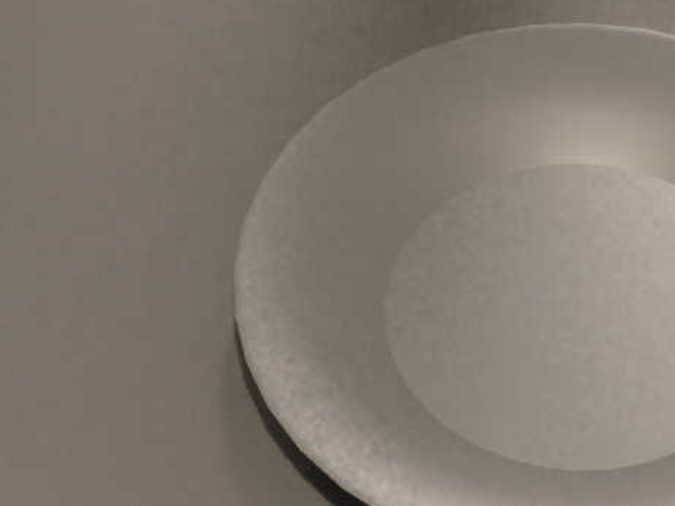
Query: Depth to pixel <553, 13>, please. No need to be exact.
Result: 109 cm
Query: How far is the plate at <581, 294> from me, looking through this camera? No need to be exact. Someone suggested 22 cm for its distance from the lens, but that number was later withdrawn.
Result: 102 cm
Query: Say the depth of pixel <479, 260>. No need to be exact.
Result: 103 cm
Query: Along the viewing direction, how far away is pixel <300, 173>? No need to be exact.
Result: 103 cm
